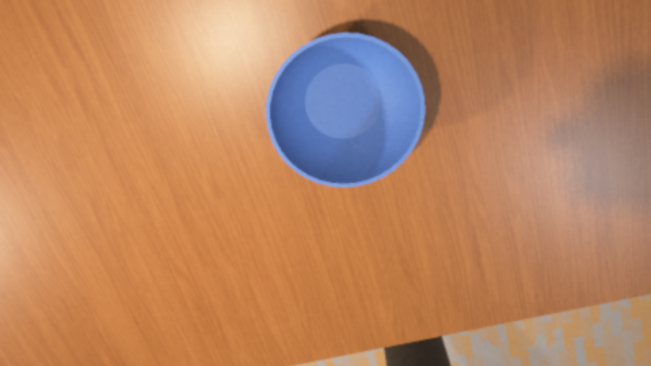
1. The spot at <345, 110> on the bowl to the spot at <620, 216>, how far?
25 cm
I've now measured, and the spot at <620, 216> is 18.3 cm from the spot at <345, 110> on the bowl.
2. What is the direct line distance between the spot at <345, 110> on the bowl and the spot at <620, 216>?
18.3 cm
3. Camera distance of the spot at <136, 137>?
29.4 cm
